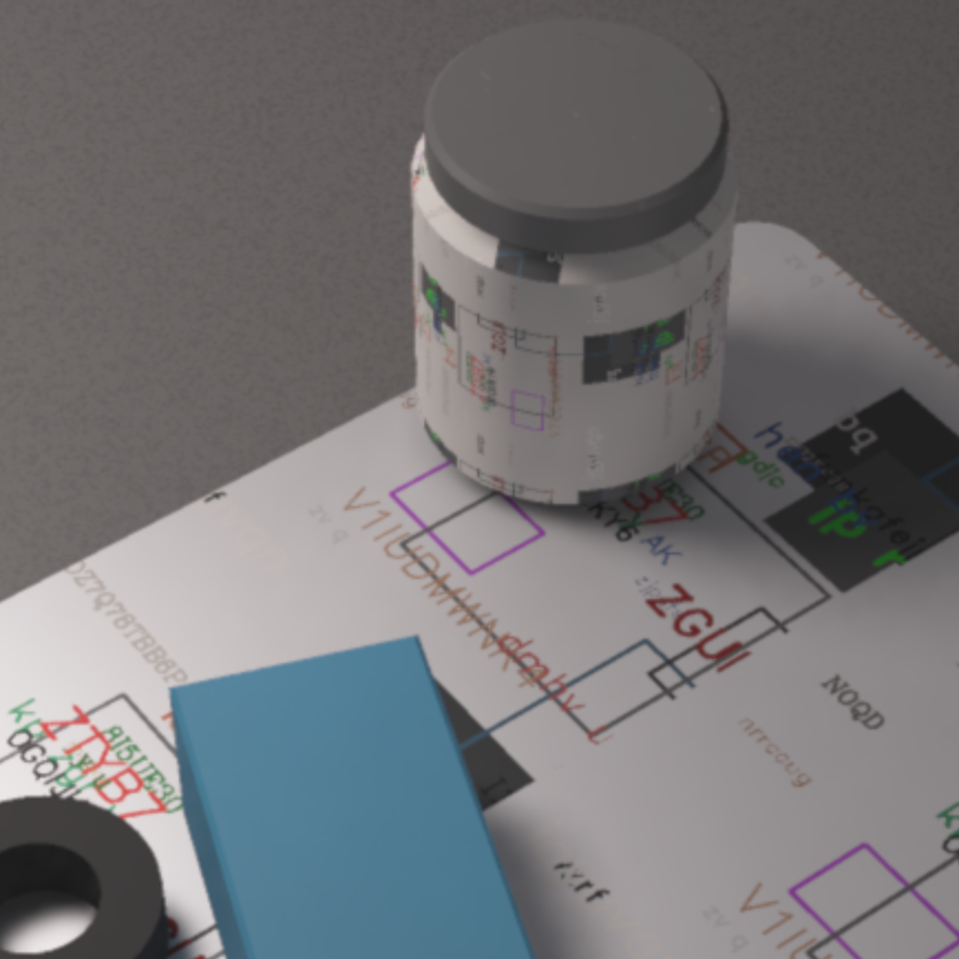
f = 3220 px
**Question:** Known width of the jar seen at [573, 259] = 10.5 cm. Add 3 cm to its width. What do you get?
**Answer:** 13.5 cm

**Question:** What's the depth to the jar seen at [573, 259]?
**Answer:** approx. 103.9 cm

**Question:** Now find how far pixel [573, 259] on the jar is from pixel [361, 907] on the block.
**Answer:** approx. 23.7 cm

